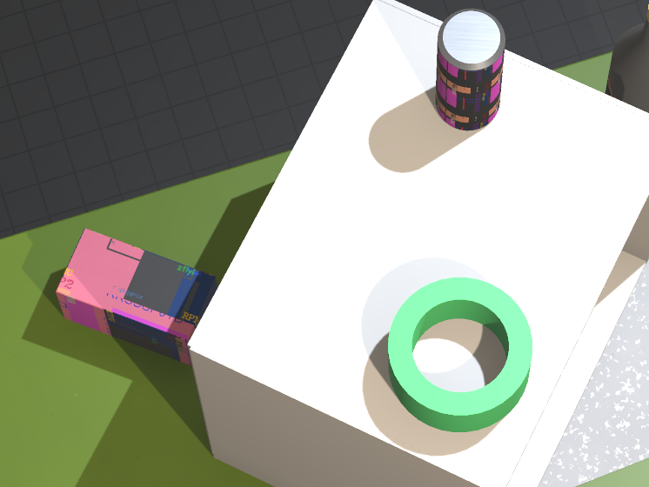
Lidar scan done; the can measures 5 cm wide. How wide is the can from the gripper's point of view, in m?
0.05 m
